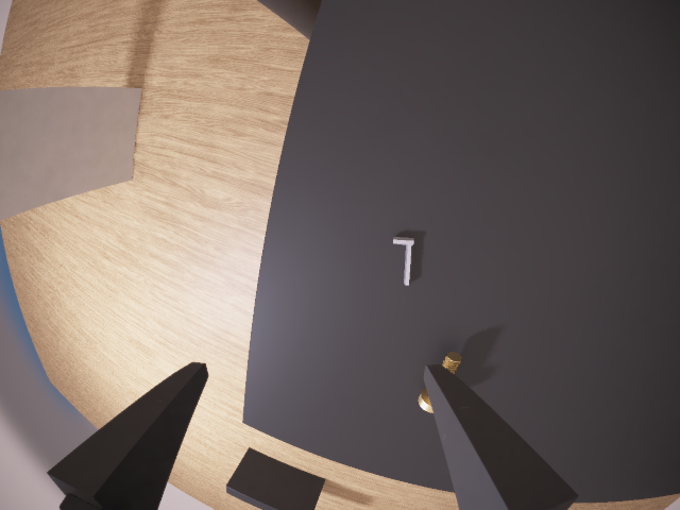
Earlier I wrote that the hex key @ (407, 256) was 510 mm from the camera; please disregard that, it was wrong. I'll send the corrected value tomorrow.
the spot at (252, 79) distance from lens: 1024 mm
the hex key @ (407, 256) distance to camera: 325 mm
